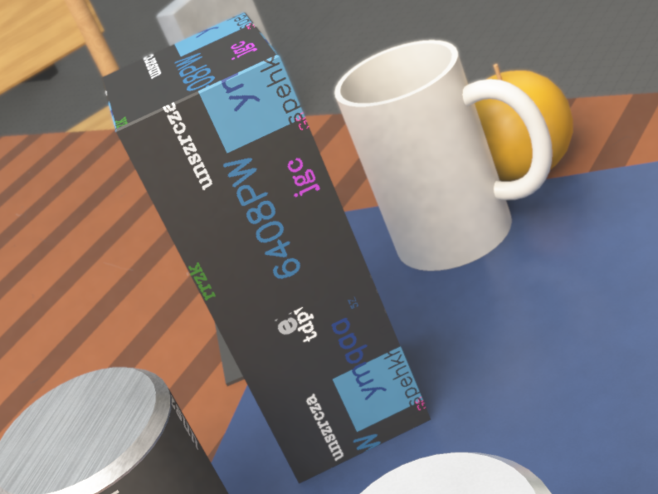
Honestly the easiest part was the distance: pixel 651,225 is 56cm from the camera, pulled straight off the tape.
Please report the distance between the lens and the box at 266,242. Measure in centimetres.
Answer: 43.8cm
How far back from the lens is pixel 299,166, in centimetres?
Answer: 42.8cm
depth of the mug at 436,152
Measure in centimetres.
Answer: 55.6cm
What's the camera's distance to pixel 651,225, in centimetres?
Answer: 56cm
